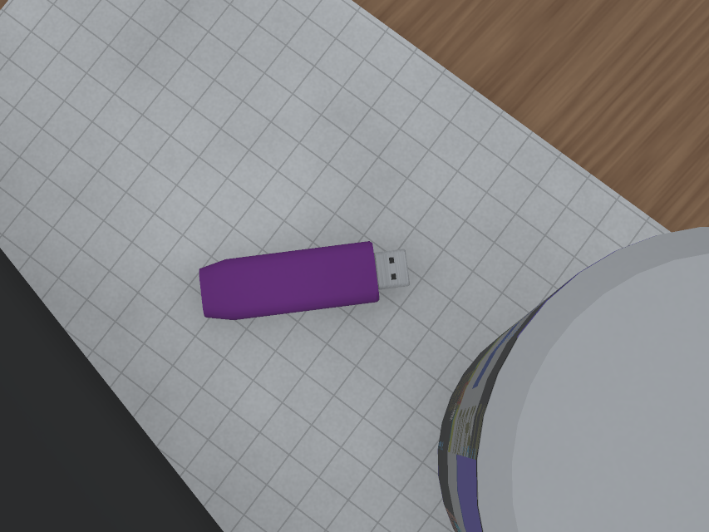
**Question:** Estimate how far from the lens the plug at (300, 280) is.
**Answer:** ~28.1 centimetres

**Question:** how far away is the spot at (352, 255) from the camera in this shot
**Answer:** ~28.1 centimetres

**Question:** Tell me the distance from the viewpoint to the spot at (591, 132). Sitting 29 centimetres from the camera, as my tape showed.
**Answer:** 29 centimetres

